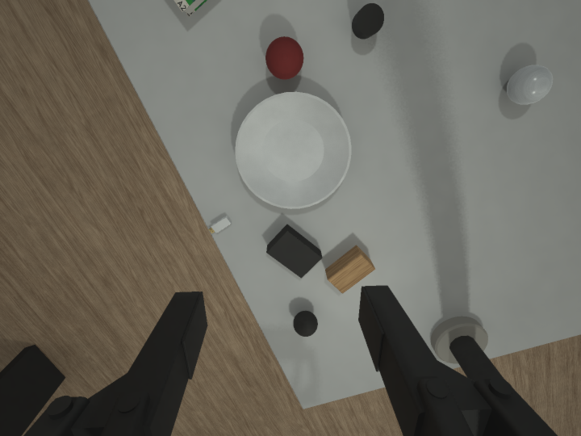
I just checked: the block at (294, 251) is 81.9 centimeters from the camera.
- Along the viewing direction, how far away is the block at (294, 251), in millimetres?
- 819 millimetres
